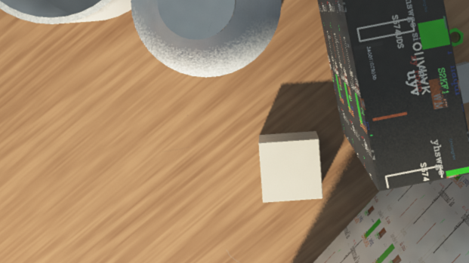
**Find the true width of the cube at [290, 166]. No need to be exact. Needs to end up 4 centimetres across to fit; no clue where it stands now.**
3 centimetres

